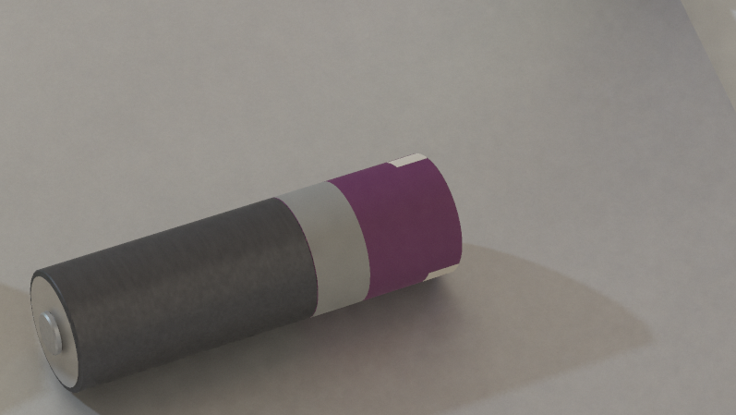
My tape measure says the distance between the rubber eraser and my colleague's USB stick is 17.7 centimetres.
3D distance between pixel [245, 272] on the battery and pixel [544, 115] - 8.3 centimetres
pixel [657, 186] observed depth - 70.1 centimetres
